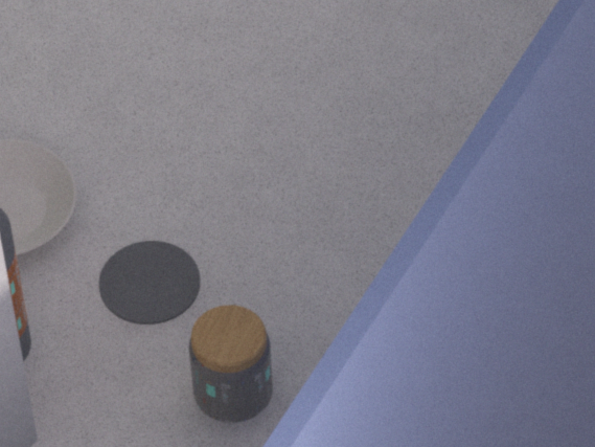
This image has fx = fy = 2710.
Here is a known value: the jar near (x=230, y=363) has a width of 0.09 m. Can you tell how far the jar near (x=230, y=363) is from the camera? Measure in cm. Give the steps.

Actual span: about 9.0 cm (from the question)
Edges: (191, 366), (270, 361)
Apparent span = sqrt((270 - 191)^2 + (366 - 361)^2) = 79 px
Depth = focal length * actual span / apparent span = 2710 * 9.0 / 79 = 308.7 cm
